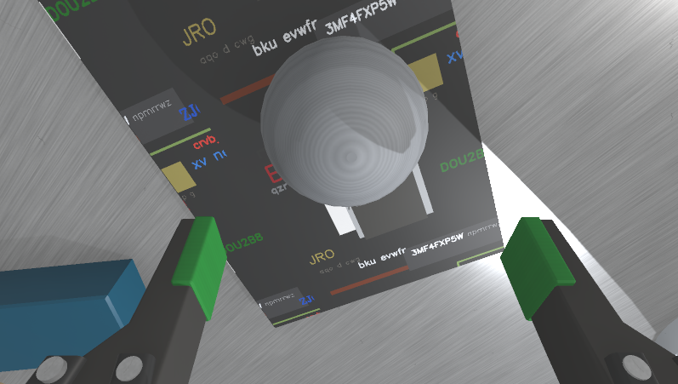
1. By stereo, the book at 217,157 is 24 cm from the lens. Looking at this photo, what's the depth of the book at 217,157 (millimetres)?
240 millimeters
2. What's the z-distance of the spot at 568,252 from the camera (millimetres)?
122 millimeters
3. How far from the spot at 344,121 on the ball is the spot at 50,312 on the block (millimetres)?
276 millimeters
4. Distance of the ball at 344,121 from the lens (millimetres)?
147 millimeters
